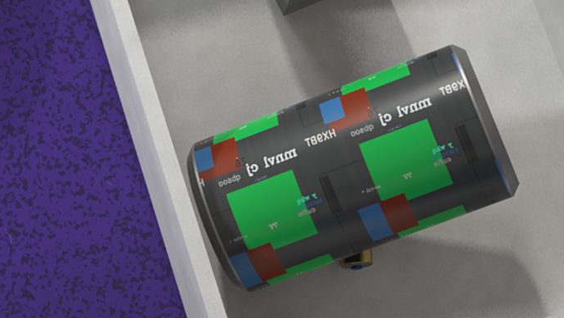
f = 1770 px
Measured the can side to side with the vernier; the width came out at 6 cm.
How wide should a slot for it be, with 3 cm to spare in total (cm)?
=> 9 cm
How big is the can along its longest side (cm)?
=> around 11 cm
